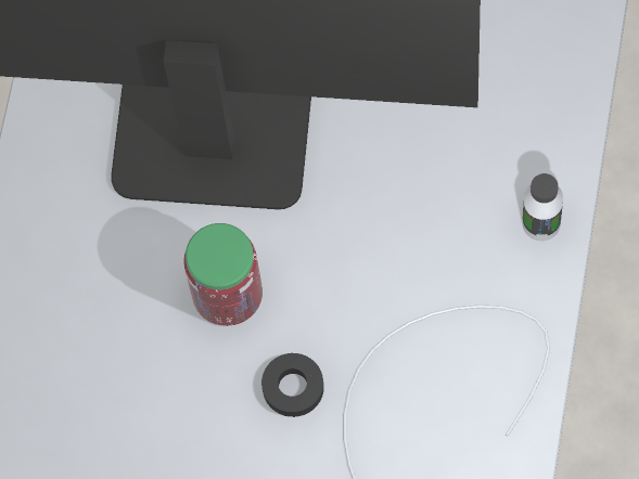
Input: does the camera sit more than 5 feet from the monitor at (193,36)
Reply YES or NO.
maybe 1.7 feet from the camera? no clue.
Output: YES
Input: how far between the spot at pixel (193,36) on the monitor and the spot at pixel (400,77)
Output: approximately 0.8 feet
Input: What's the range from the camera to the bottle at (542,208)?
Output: approximately 10.7 feet
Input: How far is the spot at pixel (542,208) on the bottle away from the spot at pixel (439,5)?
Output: approximately 1.1 feet
